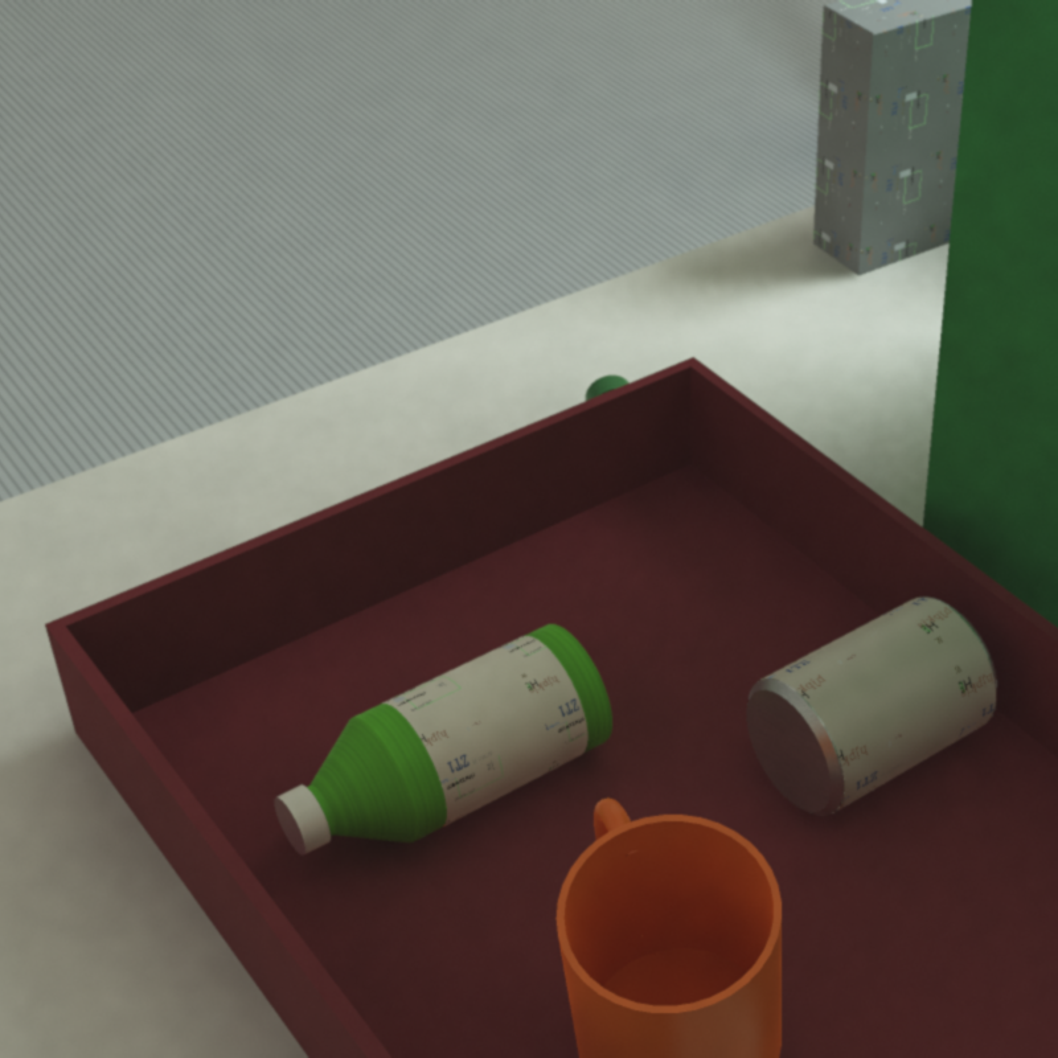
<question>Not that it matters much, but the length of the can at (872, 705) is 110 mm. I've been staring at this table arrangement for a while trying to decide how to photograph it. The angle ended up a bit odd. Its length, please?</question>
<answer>110 mm.</answer>
